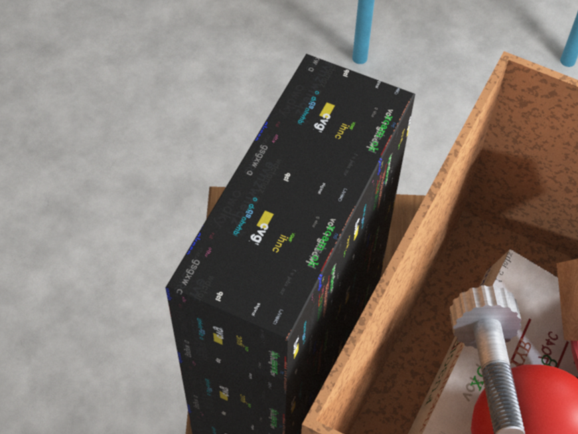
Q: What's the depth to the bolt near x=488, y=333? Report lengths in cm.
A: 57.2 cm
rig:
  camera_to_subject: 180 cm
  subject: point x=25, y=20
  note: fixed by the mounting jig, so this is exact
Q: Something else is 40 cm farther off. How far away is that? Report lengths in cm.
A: 220 cm
